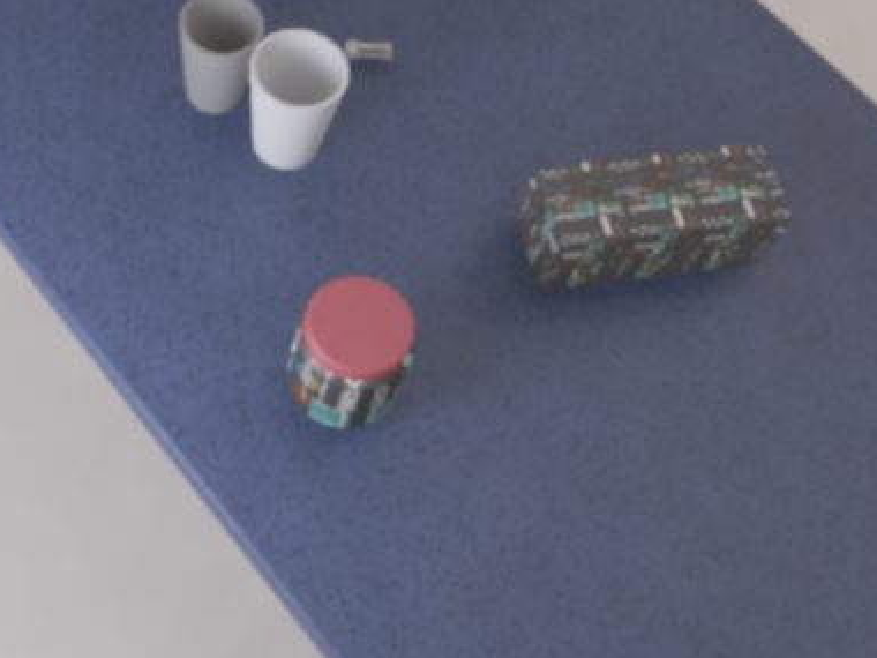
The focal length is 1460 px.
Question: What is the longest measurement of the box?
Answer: 20.7 cm.

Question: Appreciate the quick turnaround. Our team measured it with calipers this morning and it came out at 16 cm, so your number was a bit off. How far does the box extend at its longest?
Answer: 16 cm.

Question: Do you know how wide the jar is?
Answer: 6.3 cm.

